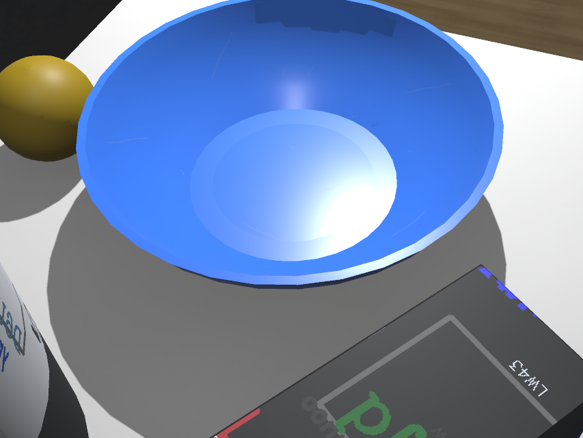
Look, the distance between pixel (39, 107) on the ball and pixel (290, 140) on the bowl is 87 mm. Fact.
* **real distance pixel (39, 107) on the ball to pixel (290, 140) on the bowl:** 87 mm.
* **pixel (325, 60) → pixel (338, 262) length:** 90 mm.
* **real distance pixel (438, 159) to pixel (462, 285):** 73 mm.
